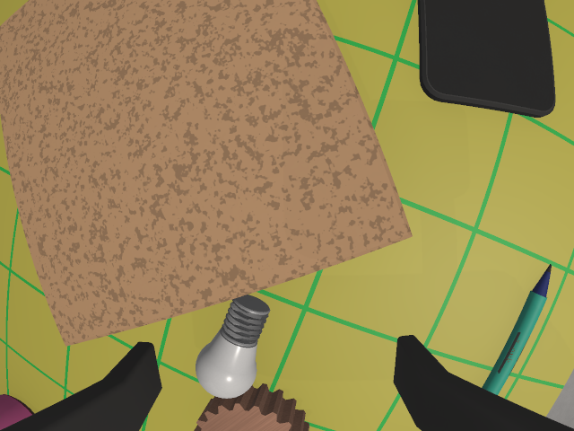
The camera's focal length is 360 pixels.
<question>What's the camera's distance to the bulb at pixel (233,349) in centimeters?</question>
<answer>That's 14 centimeters.</answer>
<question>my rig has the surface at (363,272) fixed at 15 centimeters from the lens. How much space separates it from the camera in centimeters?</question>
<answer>It's 15 centimeters away.</answer>
